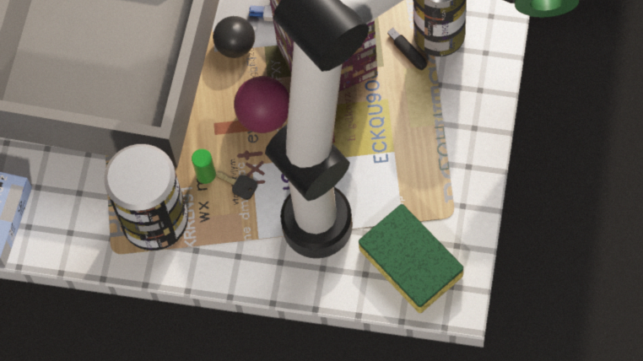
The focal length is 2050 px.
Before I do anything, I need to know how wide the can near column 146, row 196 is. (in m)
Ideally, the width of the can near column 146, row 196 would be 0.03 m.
0.06
